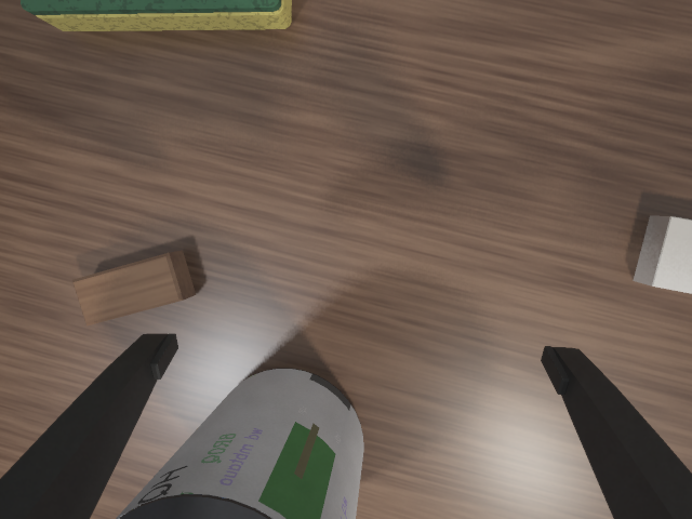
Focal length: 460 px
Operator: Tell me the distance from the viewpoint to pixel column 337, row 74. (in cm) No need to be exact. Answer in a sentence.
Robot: Pixel column 337, row 74 sits about 21 cm away.
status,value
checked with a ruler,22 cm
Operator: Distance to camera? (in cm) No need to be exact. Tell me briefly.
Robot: Depth: 22 cm.
